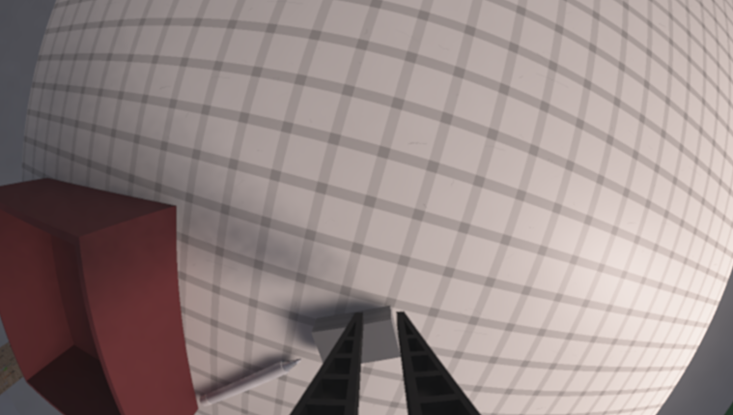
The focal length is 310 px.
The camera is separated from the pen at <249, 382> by 20.1 cm.
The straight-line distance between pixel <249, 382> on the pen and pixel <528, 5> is 33.4 cm.
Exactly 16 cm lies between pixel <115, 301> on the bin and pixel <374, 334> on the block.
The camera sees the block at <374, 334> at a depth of 18.2 cm.
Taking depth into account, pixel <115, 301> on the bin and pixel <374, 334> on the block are 16 cm apart.
